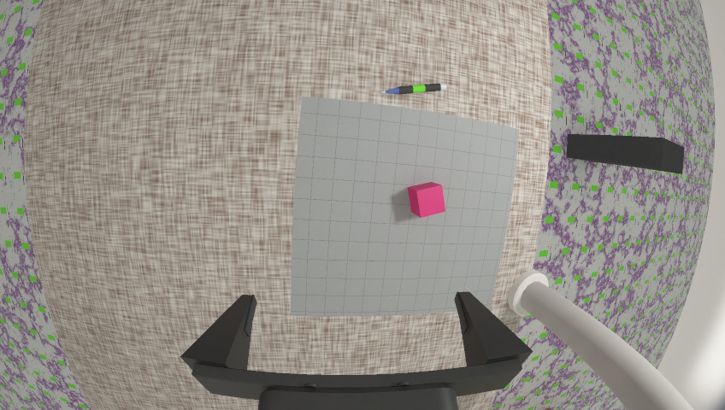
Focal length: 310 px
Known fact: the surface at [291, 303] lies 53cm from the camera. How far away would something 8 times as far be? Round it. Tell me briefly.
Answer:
That comes to 424cm.
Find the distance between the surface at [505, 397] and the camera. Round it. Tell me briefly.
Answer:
Along the camera's viewing axis, the surface at [505, 397] is 213cm out.
